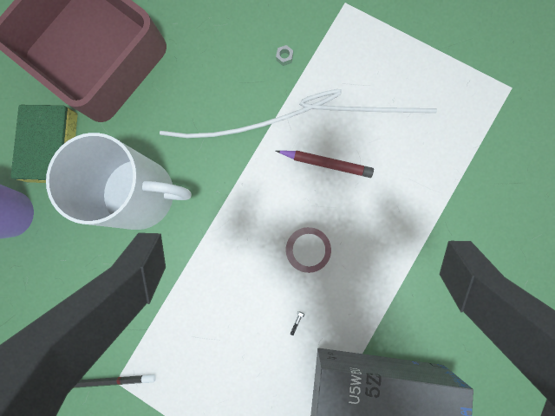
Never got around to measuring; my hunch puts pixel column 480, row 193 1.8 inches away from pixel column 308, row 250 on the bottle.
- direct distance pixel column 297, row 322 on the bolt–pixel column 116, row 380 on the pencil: 8.5 inches.
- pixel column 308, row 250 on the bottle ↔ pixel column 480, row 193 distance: 9.1 inches.
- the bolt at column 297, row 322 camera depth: 17.1 inches.
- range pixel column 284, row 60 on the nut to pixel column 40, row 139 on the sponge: 11.9 inches.
